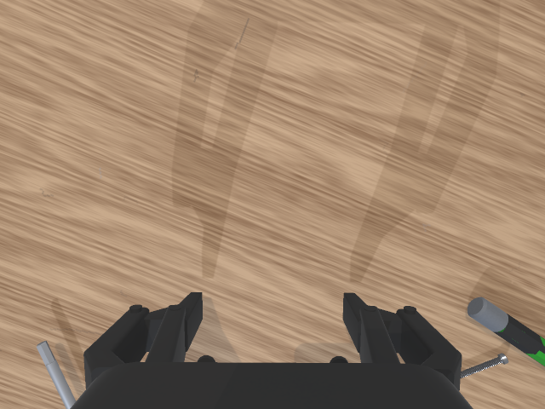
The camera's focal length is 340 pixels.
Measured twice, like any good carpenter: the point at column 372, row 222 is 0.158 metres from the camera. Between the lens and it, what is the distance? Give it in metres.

0.158

